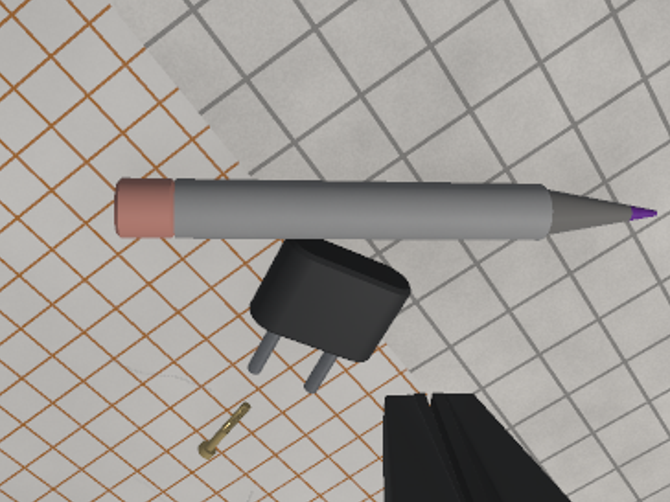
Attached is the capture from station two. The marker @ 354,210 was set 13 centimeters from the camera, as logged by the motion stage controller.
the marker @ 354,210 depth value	13 centimeters
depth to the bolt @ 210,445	16.4 centimeters
